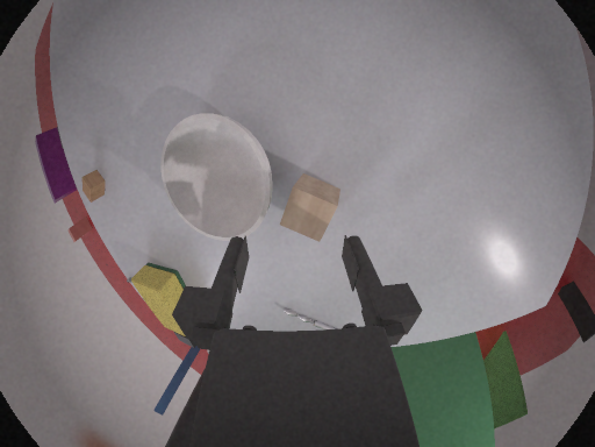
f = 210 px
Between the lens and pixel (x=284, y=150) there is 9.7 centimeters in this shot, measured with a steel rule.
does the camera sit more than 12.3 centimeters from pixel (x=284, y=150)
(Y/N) N
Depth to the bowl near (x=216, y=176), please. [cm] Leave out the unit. 10.9
